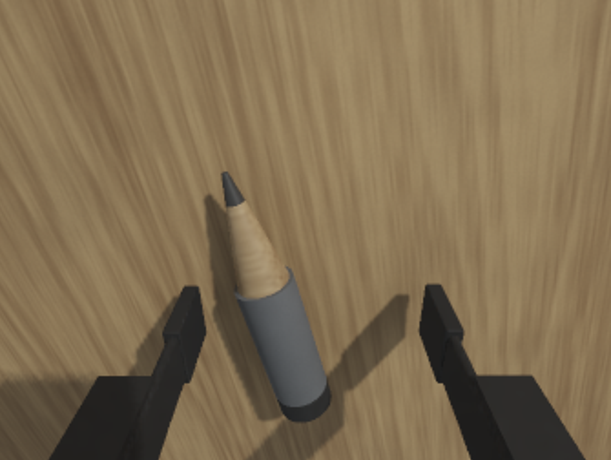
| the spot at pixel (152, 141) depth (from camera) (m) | 0.11 |
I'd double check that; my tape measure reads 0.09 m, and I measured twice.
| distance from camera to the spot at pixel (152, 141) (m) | 0.09 |
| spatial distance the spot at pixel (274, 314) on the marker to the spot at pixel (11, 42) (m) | 0.08 |
